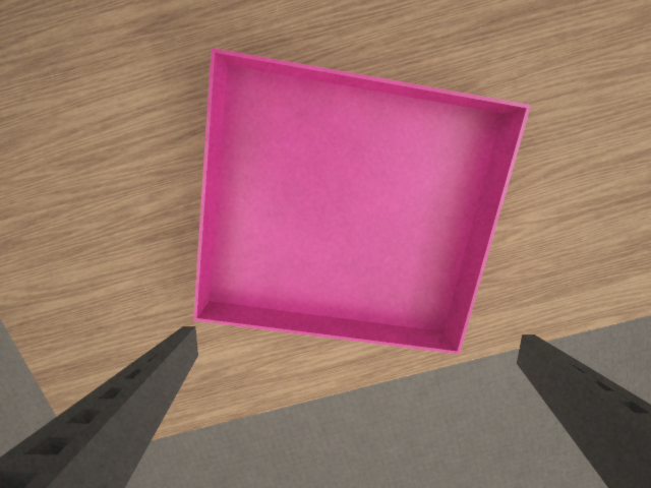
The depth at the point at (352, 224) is 38.9 centimeters.
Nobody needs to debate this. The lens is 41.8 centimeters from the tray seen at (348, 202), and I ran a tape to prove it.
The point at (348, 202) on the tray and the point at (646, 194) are 37.4 centimeters apart.
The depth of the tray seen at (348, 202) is 41.8 centimeters.
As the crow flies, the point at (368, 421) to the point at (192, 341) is 138.4 centimeters.
